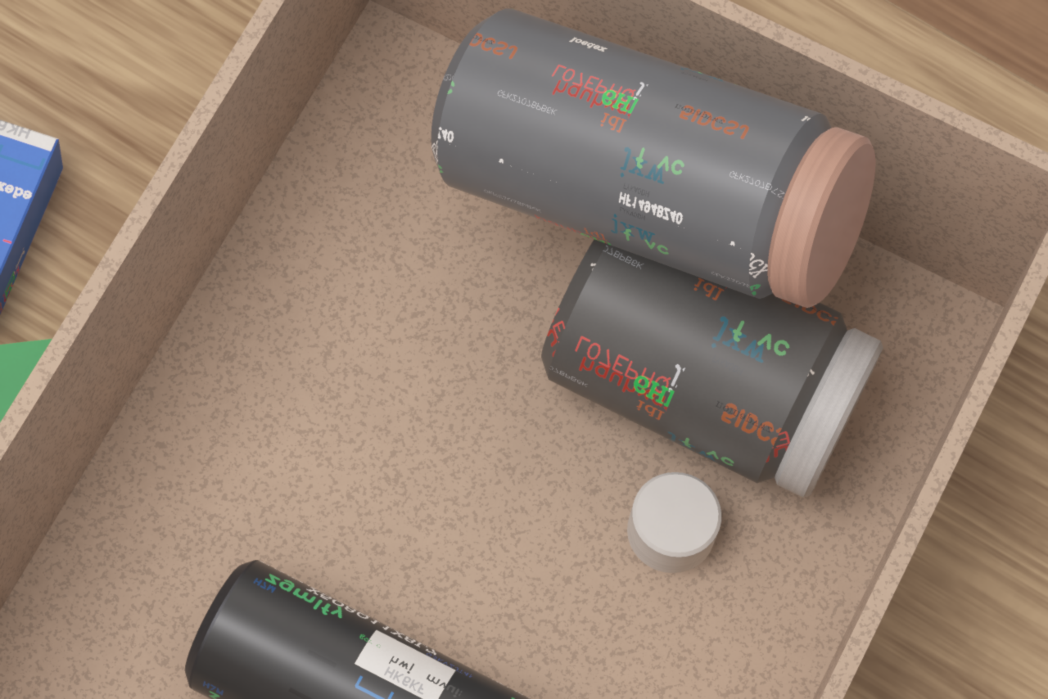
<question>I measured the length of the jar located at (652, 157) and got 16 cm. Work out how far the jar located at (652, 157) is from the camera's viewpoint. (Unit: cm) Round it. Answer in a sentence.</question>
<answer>In camera coordinates, the jar located at (652, 157) has a depth of 110 cm.</answer>
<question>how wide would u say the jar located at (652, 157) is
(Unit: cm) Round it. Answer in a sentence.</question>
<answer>In reality, the jar located at (652, 157) is 7 cm wide.</answer>
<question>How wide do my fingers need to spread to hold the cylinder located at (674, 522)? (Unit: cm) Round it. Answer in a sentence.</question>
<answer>For the cylinder located at (674, 522), the width is 3 cm.</answer>
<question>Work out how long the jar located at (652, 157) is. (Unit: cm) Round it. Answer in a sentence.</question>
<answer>The longest visible dimension of the jar located at (652, 157) is 16 cm.</answer>
